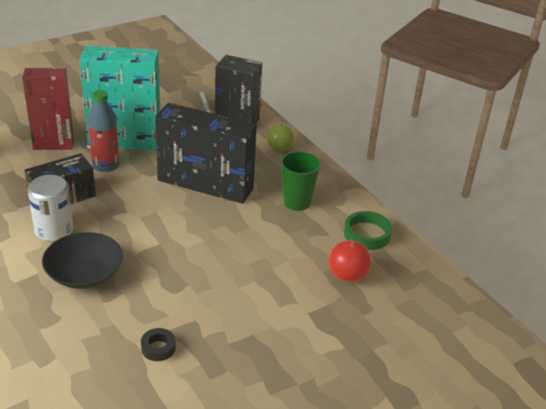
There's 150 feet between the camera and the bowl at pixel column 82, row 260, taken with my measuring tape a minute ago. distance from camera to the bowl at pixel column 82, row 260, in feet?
Roughly 5 feet. The 150 feet figure must have the wrong number or unit.

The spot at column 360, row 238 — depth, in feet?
about 5.2 feet

